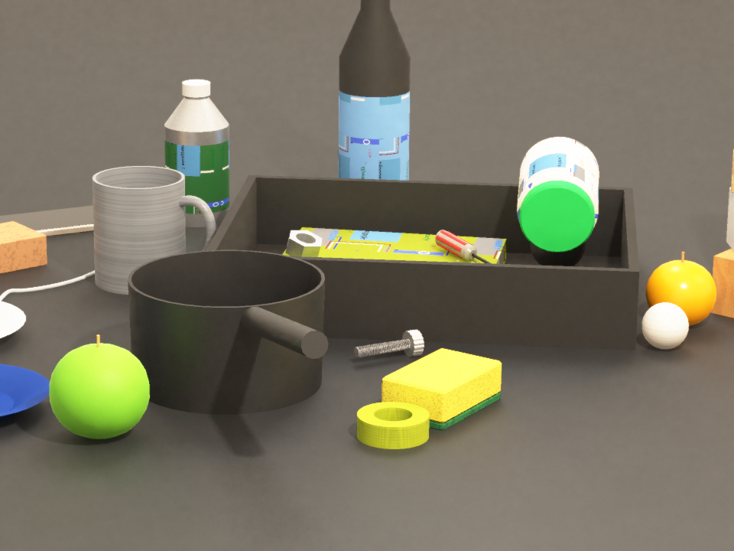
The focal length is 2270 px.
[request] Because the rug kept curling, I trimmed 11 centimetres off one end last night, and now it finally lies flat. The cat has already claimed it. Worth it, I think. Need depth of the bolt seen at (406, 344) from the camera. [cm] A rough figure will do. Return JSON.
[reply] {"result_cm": 205}
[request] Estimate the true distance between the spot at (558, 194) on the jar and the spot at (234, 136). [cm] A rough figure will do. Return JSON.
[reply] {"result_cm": 77}
